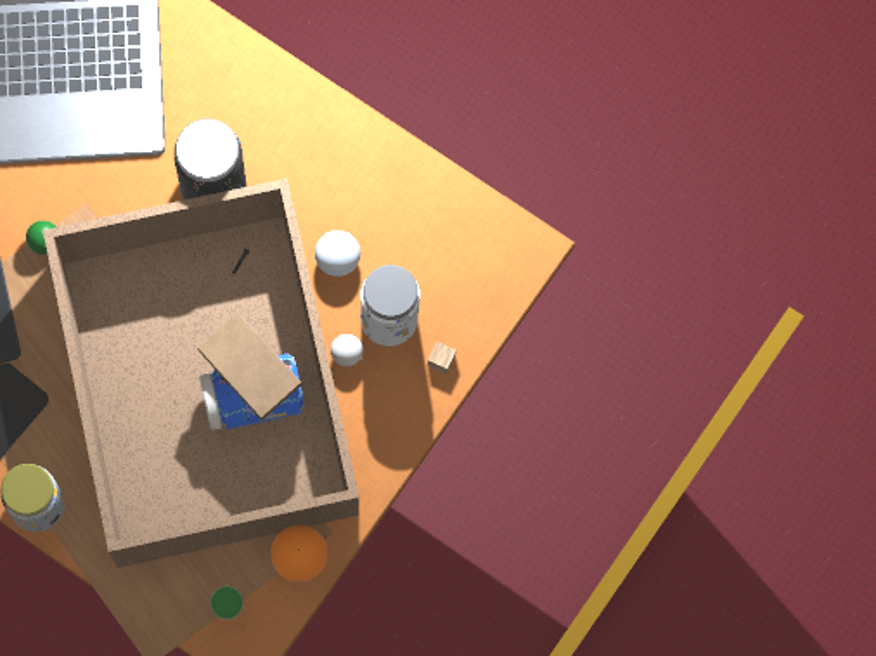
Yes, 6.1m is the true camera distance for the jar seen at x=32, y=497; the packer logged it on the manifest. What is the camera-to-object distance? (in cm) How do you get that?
Depth = 610.0 cm (as stated)
So the depth is 610.0 cm.
